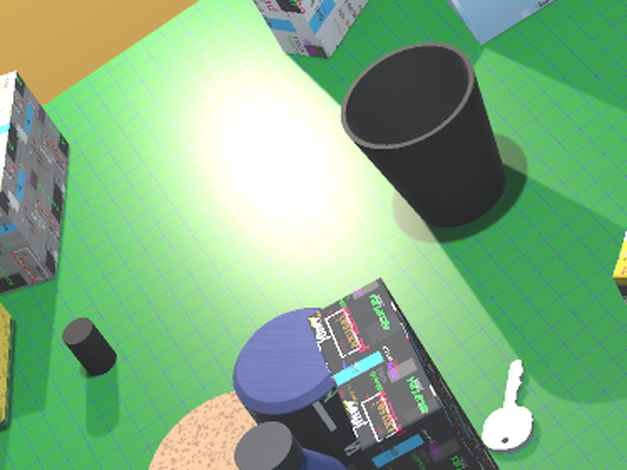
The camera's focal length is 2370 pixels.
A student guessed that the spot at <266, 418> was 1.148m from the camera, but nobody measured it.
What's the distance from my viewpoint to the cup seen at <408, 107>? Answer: 1.384m
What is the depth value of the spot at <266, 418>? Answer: 1.177m
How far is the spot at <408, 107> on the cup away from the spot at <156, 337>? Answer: 0.204m
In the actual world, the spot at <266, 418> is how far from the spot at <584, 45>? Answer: 0.375m
